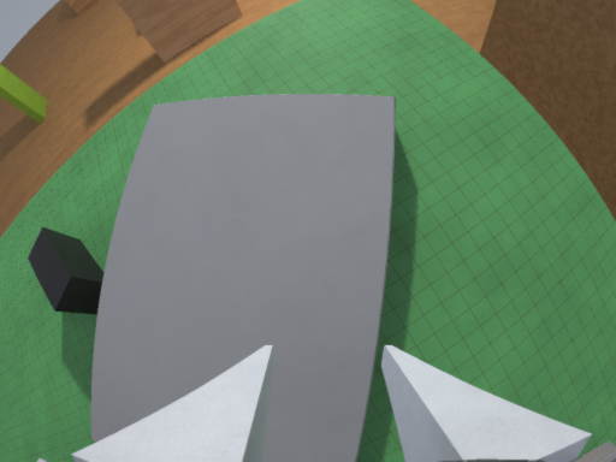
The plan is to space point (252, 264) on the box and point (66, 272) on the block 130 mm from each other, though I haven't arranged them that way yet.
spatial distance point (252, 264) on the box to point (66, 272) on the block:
125 mm
